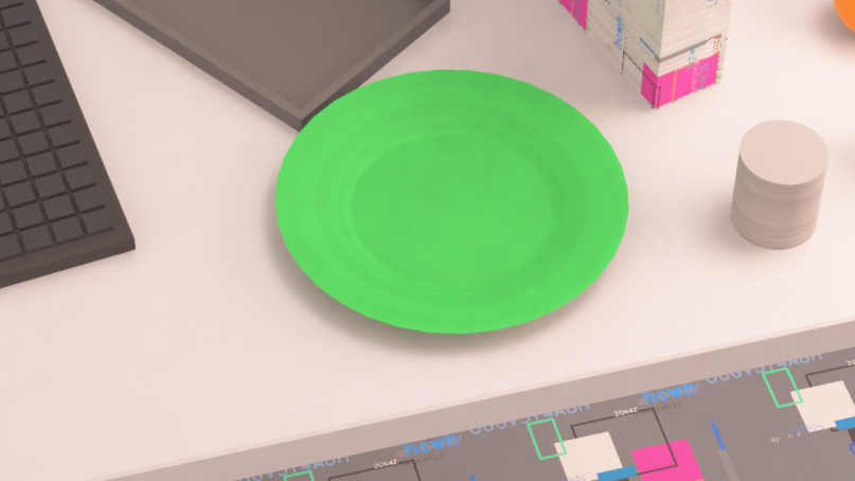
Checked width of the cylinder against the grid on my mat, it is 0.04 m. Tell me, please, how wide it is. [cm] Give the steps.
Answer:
Physical size ≈ 4.0 cm (your figure)
No estimate is needed, so the answer is 4.0 cm.
